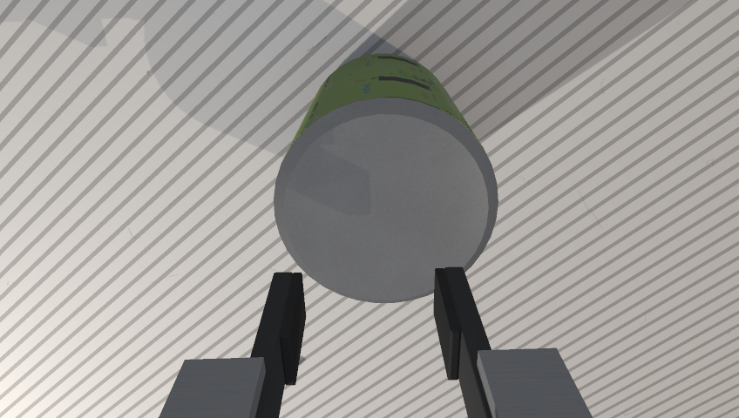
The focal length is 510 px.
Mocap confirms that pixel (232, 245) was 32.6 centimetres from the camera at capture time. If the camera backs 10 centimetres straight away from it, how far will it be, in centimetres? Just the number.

42.6

